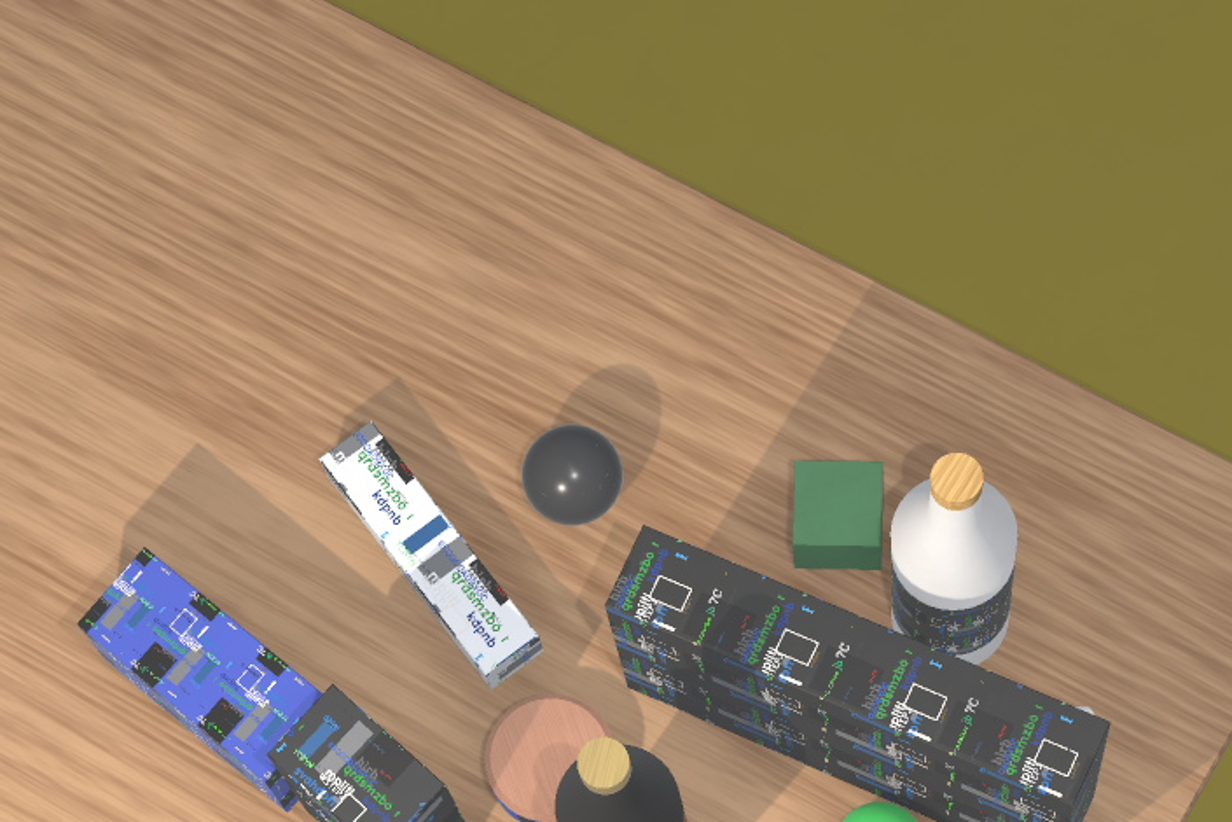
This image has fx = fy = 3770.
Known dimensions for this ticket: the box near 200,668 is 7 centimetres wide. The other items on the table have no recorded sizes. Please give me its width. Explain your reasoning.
Real size = 7.0 cm (as stated)
No estimate is needed, so the answer is 7.0 cm.
